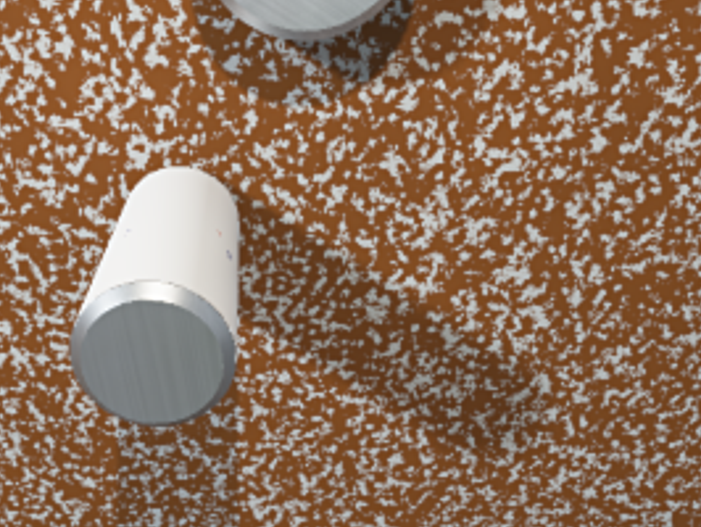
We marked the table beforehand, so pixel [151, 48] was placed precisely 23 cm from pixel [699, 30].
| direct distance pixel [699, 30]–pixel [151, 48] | 23 cm |
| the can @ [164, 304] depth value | 23 cm |
